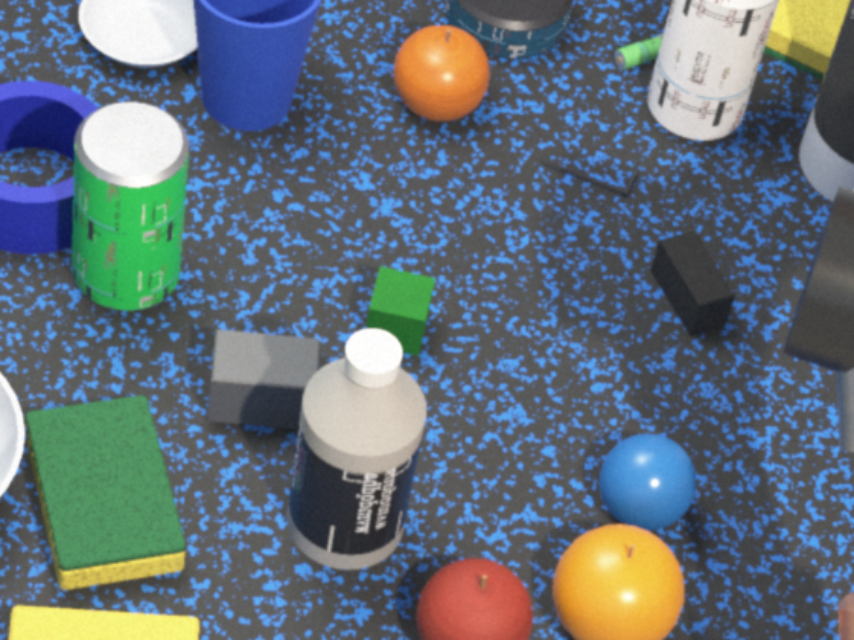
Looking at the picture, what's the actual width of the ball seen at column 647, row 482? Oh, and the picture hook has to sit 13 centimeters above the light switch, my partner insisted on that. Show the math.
Depth ≈ 154.2 cm
Opposite edges: (600, 482), (694, 482)
Size in pixels = 694 - 600 = 94 px
Focal length ≈ 2650 px
Real size = depth · size in pixels / focal length = 154.2 · 94 / 2650 = 5.5 cm
